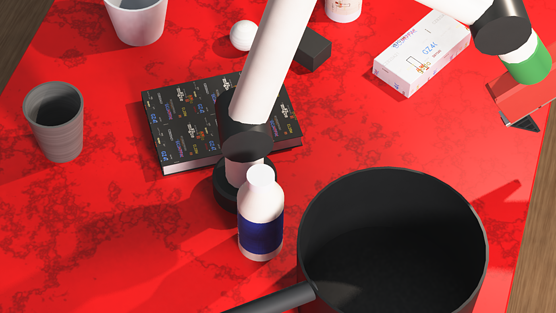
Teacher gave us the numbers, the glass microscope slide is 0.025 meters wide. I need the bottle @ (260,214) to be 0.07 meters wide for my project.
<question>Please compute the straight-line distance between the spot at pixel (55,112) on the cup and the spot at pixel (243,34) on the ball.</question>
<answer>0.26 meters</answer>
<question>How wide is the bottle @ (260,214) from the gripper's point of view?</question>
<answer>0.05 meters</answer>
